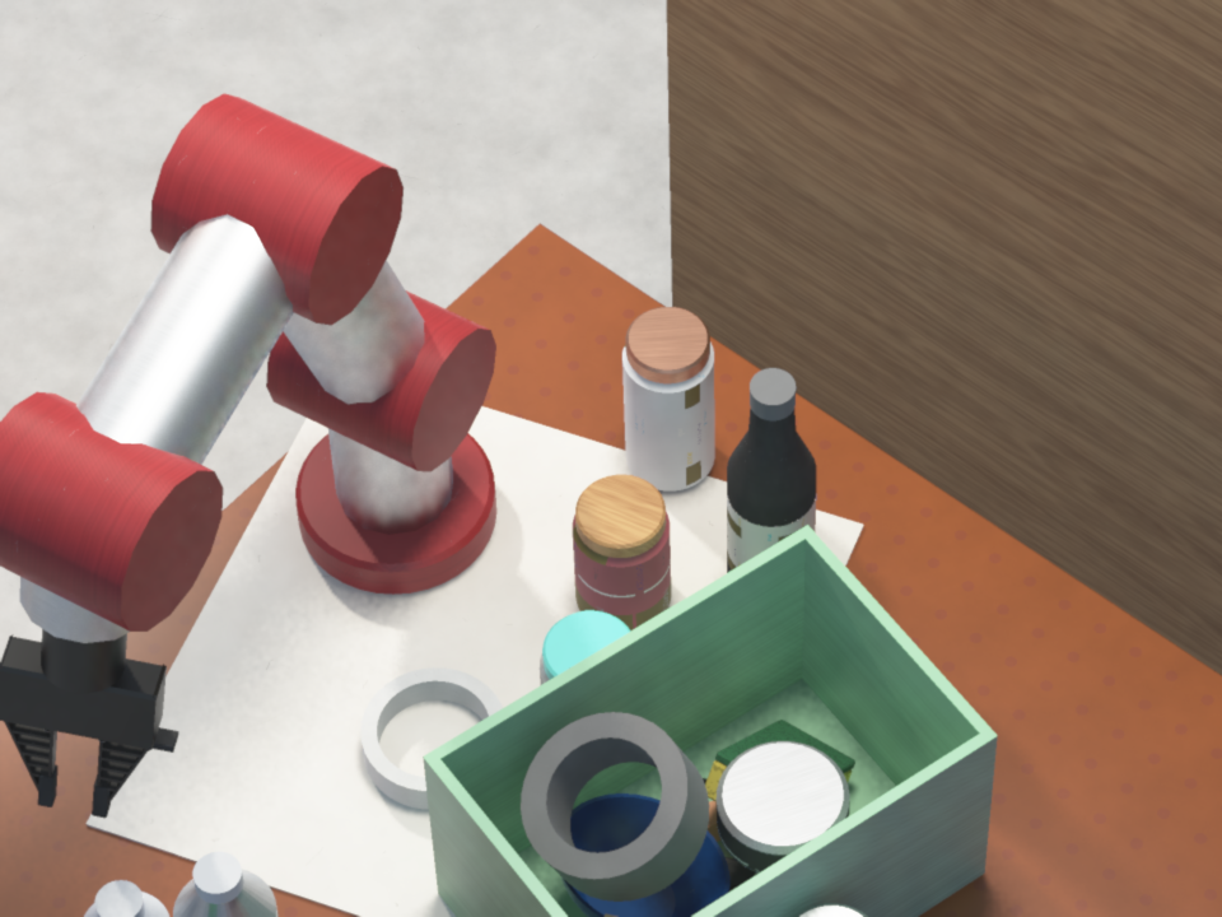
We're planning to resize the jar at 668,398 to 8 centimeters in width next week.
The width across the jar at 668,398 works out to 6 centimeters.
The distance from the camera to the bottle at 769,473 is 285 centimeters.
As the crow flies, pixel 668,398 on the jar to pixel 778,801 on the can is 33 centimeters.
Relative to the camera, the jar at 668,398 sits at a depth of 295 centimeters.
